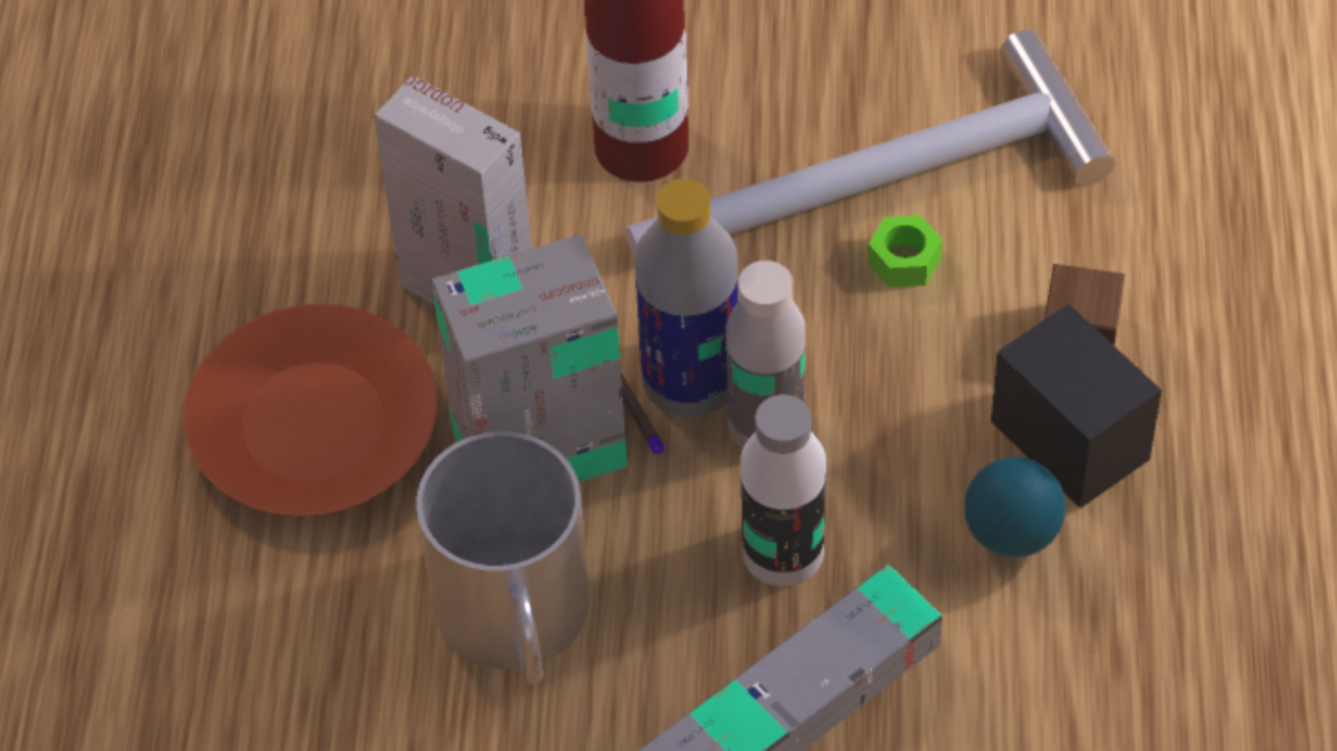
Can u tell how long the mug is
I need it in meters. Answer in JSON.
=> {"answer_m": 0.13}
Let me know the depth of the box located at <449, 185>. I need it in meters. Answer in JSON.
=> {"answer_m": 1.89}
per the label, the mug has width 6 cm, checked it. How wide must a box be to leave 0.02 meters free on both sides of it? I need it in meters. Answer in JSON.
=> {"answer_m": 0.1}
